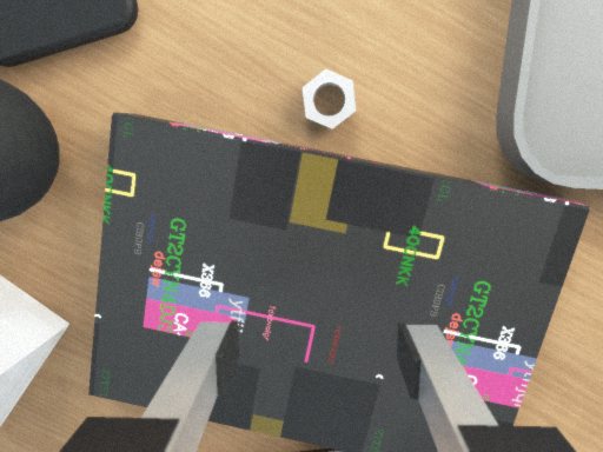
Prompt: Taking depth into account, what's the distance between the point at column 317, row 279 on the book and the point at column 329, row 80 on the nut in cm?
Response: 7.7

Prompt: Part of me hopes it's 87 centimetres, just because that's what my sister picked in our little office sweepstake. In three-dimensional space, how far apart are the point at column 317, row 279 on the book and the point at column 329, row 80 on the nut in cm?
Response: 7.7

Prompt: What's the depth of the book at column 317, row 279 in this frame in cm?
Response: 17.1

